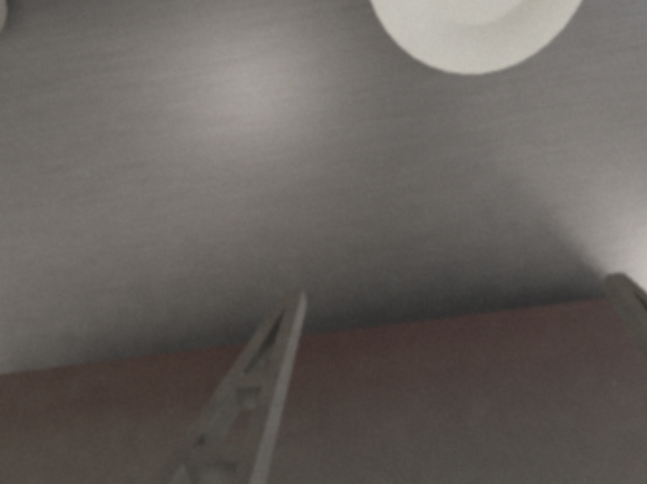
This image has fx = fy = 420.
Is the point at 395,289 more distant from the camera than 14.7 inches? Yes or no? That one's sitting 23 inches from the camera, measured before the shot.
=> yes
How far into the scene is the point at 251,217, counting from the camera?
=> 21.1 inches
